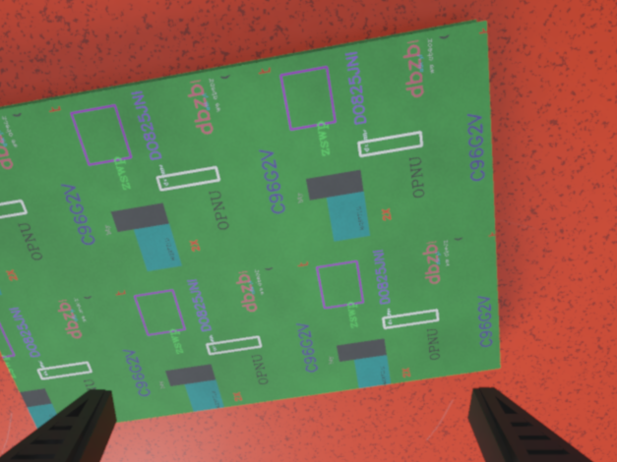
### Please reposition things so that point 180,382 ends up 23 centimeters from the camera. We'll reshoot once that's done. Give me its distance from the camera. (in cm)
22 centimeters.

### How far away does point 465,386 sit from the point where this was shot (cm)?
23 centimeters.

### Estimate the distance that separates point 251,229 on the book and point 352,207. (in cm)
4 centimeters.

